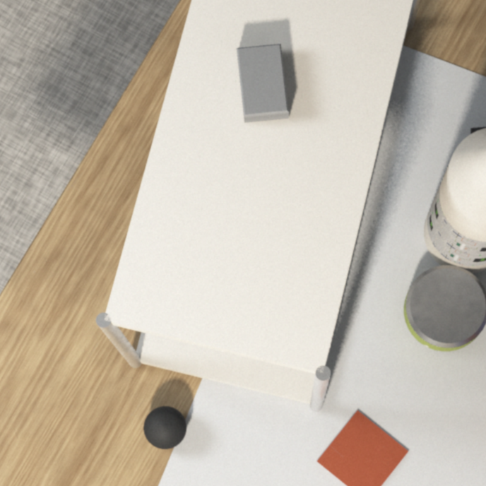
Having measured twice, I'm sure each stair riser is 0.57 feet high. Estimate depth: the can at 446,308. The can at 446,308 is at a depth of 5 feet.
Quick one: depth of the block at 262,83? The camera is separated from the block at 262,83 by 4 feet.
